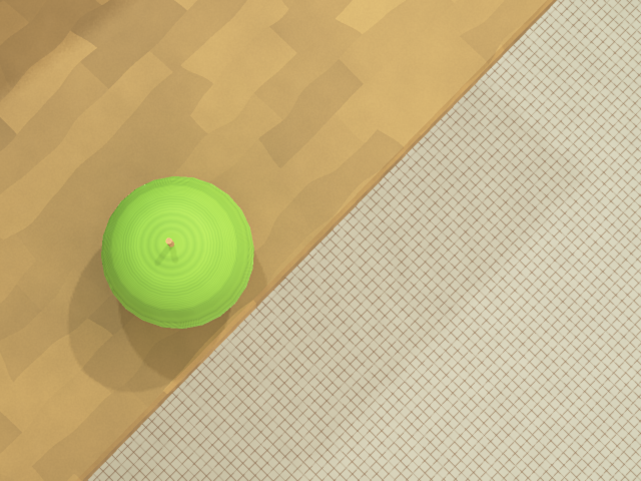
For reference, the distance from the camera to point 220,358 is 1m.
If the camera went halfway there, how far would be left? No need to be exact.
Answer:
0.5m
